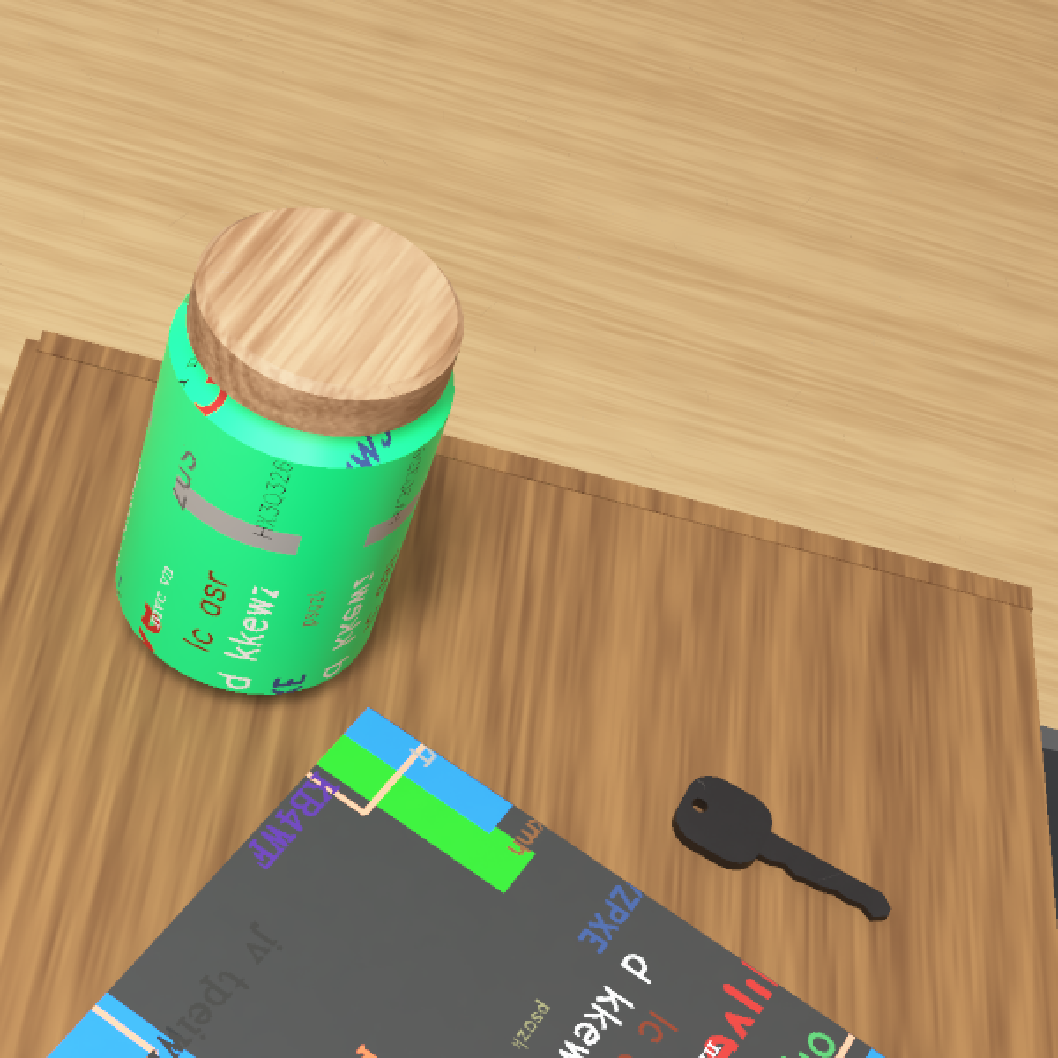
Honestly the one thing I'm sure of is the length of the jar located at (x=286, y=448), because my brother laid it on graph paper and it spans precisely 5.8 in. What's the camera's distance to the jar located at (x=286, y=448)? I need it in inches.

24.9

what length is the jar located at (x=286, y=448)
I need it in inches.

5.8

